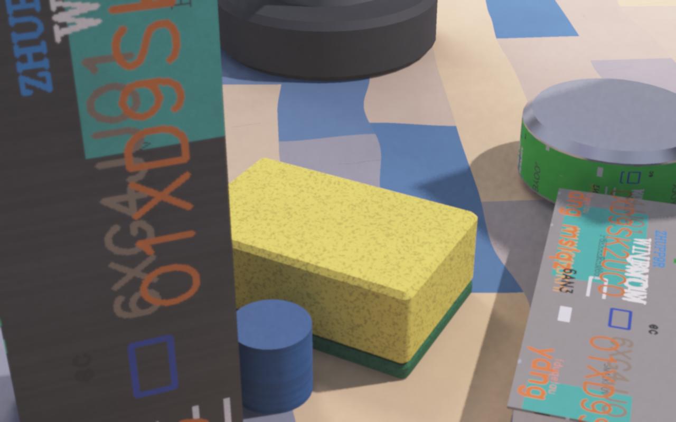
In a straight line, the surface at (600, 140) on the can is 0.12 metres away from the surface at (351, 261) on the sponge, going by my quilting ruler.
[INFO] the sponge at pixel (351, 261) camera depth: 0.308 metres
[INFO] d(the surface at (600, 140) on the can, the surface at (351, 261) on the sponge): 0.12 metres
